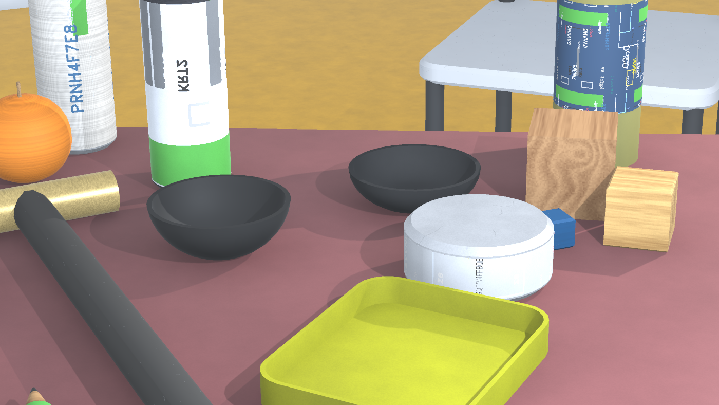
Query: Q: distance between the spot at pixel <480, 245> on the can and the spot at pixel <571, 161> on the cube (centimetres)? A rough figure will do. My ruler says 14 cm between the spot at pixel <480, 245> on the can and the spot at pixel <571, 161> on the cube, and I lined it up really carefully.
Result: 14 cm
